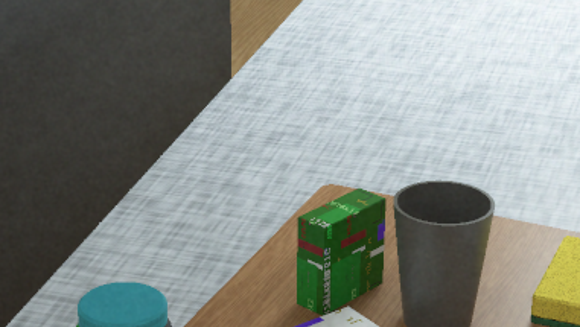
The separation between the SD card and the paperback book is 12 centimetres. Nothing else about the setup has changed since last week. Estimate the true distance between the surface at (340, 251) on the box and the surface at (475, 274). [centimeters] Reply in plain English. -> Close to 11 centimetres.
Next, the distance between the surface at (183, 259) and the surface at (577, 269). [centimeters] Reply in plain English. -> 33 centimetres or so.
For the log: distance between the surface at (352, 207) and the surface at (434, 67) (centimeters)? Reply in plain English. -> Looks like 54 centimetres.
